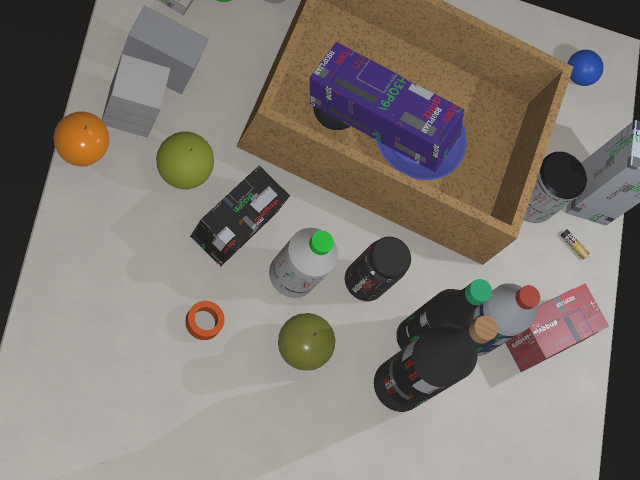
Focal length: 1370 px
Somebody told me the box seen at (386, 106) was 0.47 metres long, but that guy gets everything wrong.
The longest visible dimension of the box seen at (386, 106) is 0.22 metres.
